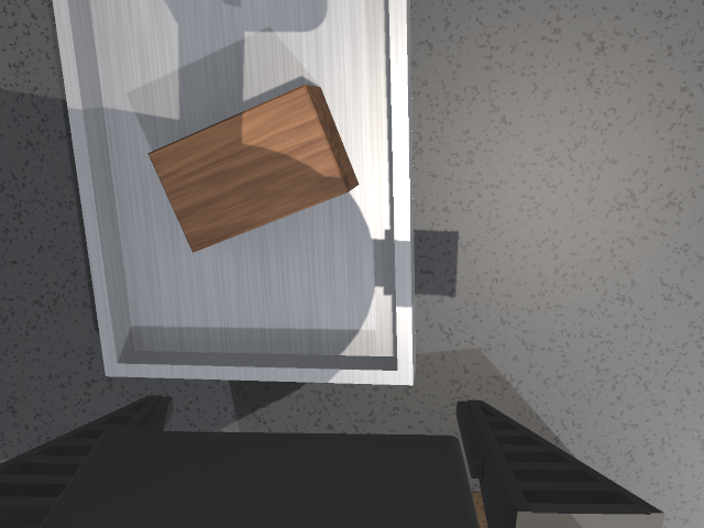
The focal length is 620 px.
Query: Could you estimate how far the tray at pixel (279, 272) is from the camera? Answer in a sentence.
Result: The distance between the lens and the tray at pixel (279, 272) is 265 mm.
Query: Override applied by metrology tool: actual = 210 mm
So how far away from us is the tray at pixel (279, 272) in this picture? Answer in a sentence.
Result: The camera sees the tray at pixel (279, 272) at a depth of 210 mm.
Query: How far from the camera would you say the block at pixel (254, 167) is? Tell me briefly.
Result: The block at pixel (254, 167) sits 180 mm from the camera.
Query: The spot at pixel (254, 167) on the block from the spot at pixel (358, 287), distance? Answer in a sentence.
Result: Measured point to point, the spot at pixel (254, 167) on the block and the spot at pixel (358, 287) are 54 mm apart.
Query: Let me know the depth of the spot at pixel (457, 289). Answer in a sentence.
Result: The camera is separated from the spot at pixel (457, 289) by 204 mm.
